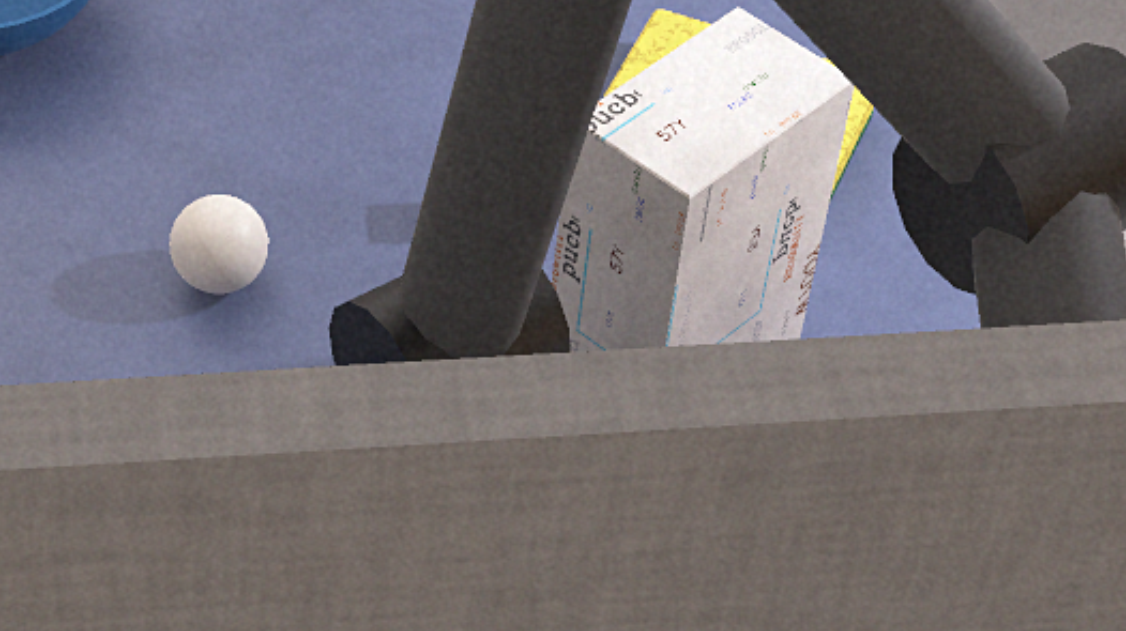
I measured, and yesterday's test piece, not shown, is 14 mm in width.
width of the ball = 41 mm.
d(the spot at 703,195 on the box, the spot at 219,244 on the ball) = 241 mm.
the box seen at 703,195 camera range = 1044 mm.
